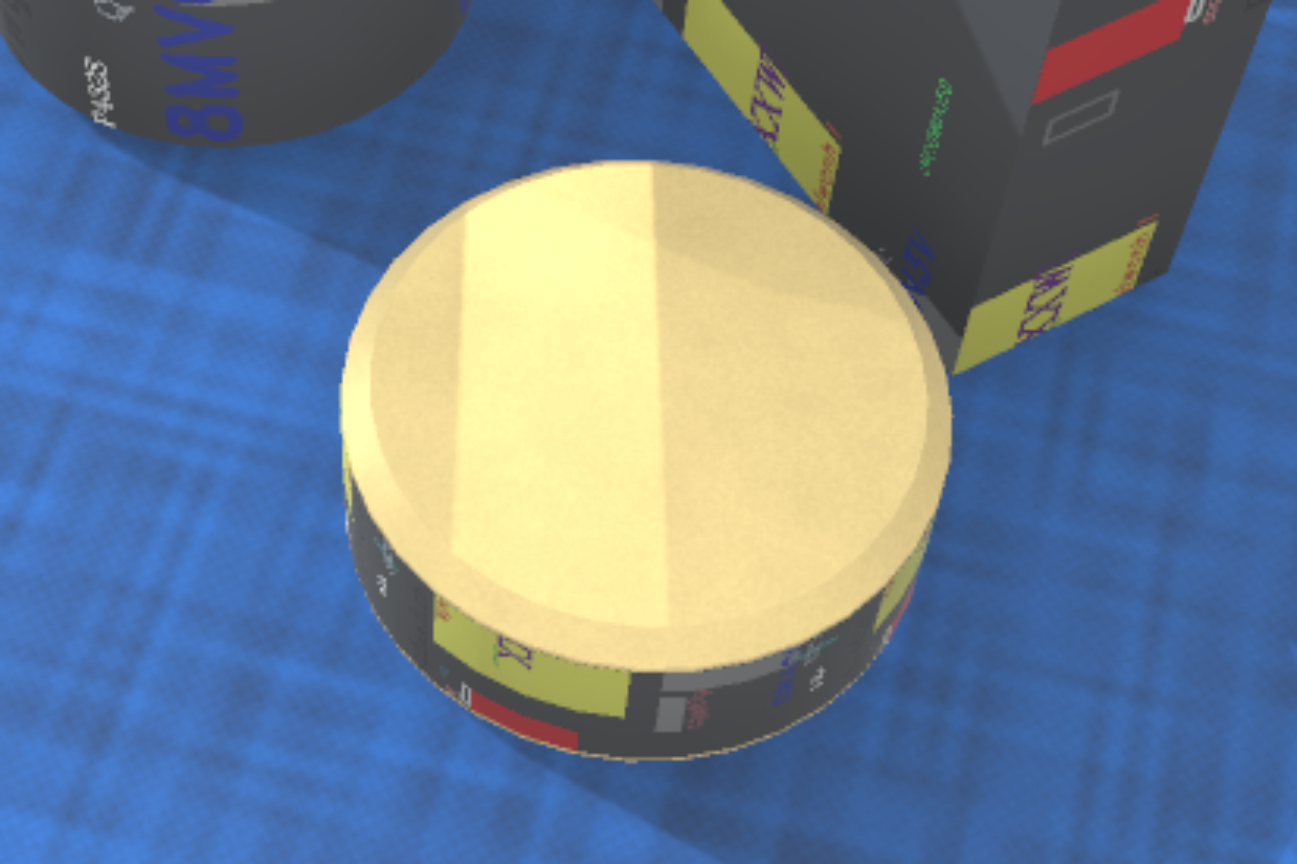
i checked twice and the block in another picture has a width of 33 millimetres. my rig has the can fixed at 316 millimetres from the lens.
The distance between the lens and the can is 316 millimetres.
